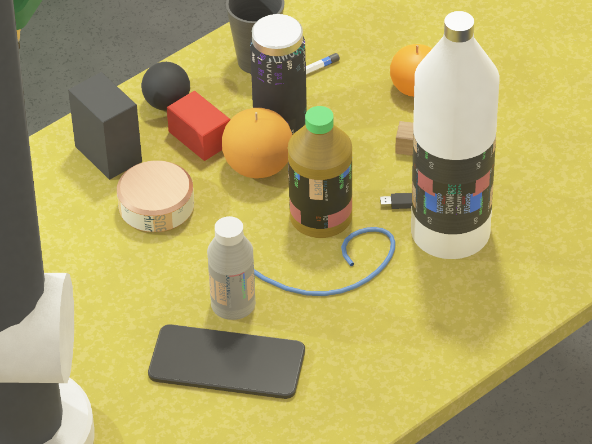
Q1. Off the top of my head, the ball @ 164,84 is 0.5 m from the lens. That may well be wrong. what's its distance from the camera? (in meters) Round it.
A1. 2.7 m

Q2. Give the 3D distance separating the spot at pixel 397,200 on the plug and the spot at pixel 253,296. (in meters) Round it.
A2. 0.2 m

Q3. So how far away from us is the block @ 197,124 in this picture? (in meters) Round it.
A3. 2.7 m

